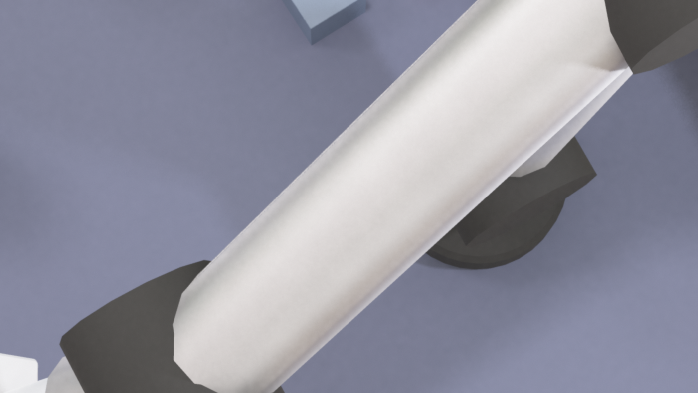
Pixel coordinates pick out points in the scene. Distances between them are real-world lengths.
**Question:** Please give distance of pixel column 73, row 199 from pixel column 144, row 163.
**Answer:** 5.2 centimeters

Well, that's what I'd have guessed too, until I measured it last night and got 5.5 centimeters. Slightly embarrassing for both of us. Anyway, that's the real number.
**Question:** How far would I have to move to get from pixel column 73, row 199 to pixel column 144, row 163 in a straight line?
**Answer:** 5.5 centimeters

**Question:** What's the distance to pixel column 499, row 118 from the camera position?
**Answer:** 90.3 centimeters

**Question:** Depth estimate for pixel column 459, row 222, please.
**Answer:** 119.4 centimeters

